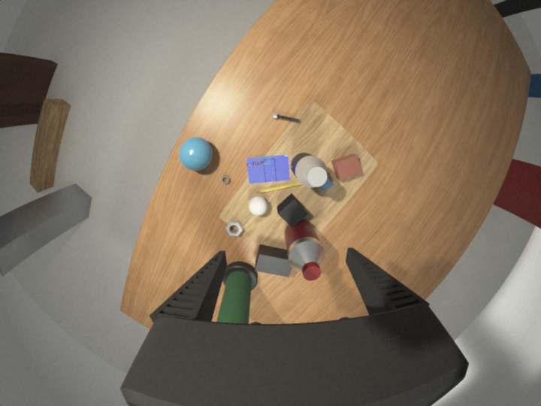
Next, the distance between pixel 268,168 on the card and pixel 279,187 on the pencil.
45 mm
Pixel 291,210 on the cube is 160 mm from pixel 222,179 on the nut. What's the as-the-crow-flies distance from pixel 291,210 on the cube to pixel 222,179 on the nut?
160 mm
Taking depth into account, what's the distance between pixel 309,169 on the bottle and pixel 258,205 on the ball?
149 mm
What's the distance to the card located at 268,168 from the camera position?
439 mm
